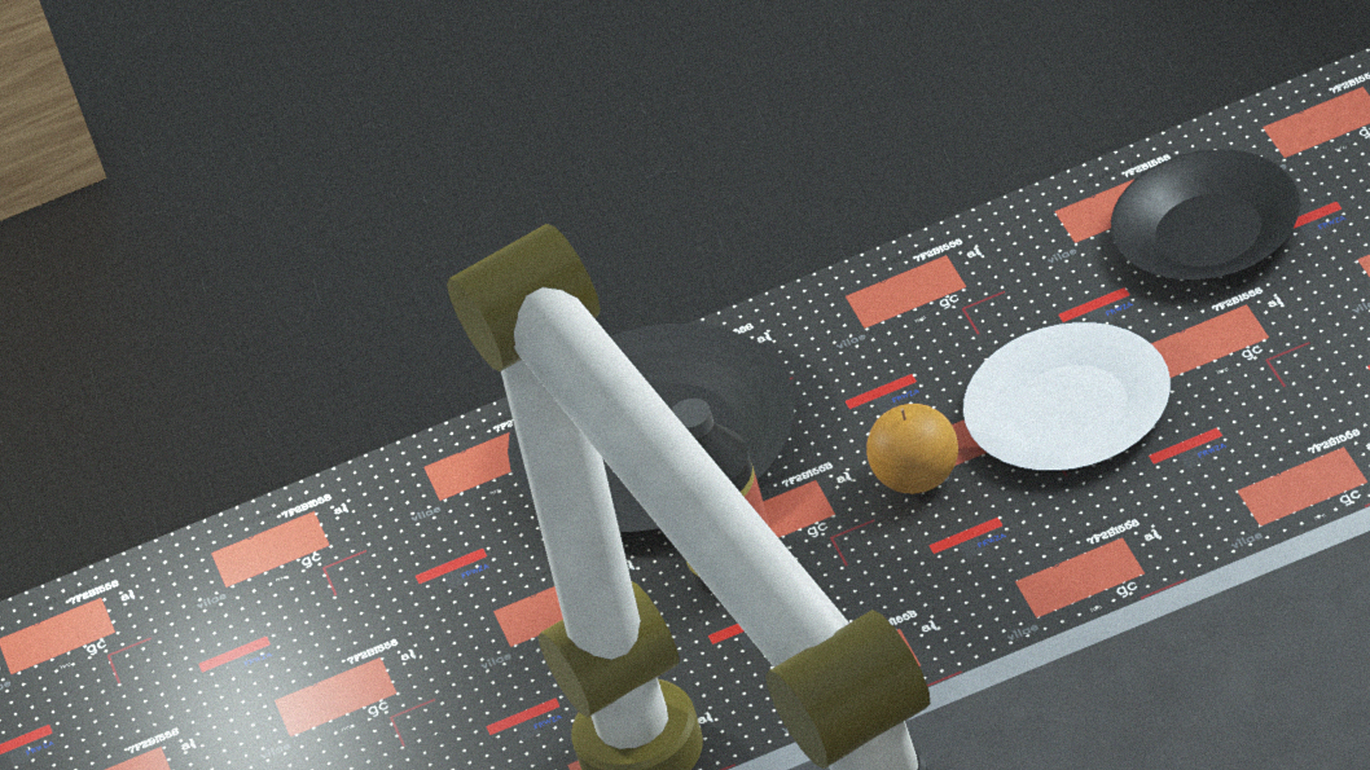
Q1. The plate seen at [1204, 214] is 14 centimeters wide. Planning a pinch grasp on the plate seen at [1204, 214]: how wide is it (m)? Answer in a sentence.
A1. Measured across, the plate seen at [1204, 214] comes to 0.14 metres.

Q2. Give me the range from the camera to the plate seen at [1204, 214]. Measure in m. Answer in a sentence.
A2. The distance from the camera to the plate seen at [1204, 214] is 4.13 metres.

